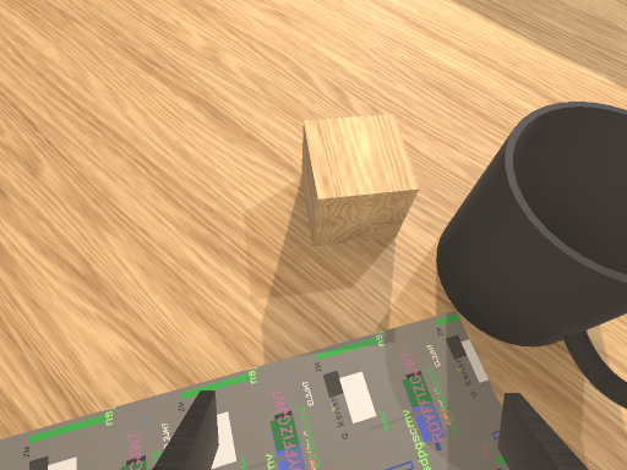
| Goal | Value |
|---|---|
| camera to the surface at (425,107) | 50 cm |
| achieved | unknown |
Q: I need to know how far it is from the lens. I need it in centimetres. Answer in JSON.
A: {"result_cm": 27.3}
